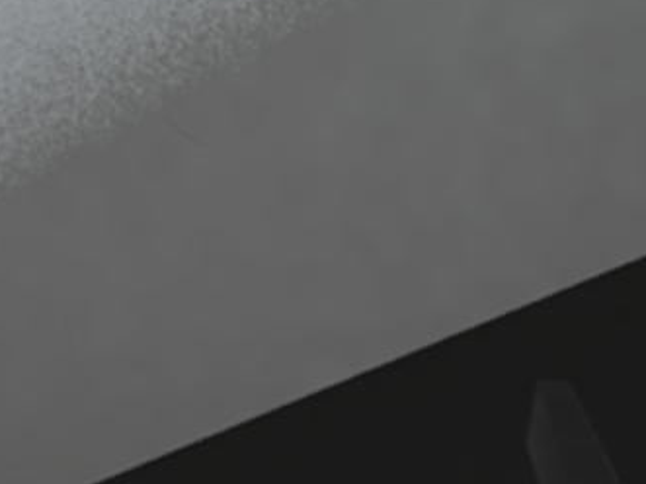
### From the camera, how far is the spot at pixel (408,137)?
38.6 centimeters.

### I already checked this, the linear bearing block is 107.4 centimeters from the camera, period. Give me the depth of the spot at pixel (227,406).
48.5 centimeters.

